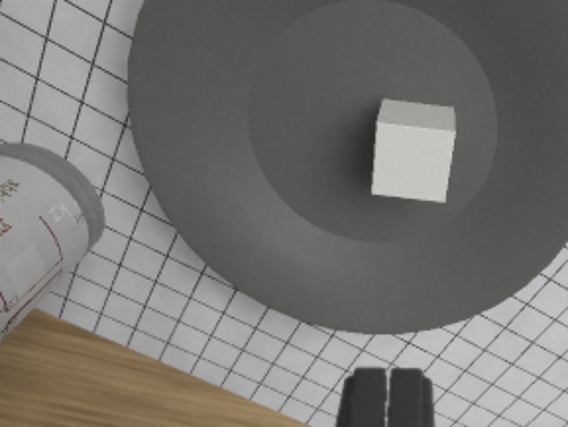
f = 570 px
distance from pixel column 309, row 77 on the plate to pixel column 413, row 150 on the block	5.4cm.
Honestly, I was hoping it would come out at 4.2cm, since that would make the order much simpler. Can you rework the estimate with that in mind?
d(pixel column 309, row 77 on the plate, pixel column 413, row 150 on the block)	5.4cm.
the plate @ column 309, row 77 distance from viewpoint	23.2cm.
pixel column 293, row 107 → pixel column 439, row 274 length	9.5cm.
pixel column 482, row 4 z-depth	19.7cm.
